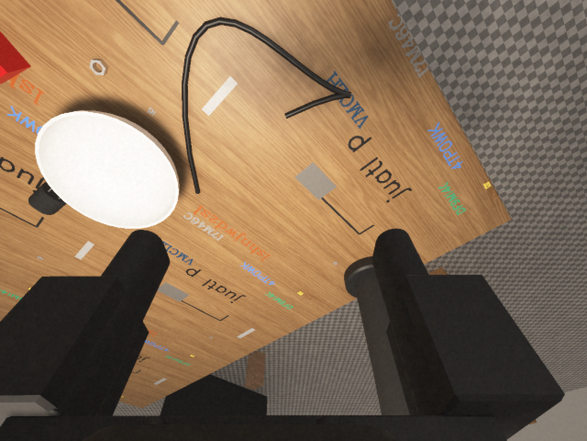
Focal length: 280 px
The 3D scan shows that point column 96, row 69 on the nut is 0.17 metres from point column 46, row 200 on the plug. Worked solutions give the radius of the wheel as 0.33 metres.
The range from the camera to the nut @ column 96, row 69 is 0.27 metres.
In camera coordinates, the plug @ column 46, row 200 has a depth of 0.33 metres.
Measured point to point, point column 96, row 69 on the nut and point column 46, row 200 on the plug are 0.17 metres apart.
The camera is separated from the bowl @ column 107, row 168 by 0.33 metres.
